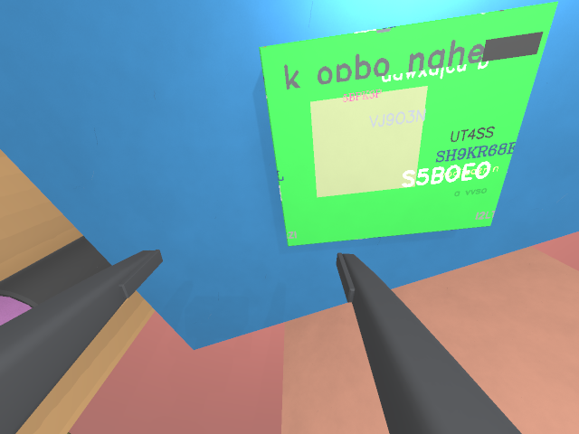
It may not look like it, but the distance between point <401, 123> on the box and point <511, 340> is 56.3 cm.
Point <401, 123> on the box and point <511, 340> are 56.3 cm apart.
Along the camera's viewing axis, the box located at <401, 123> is 15.3 cm out.
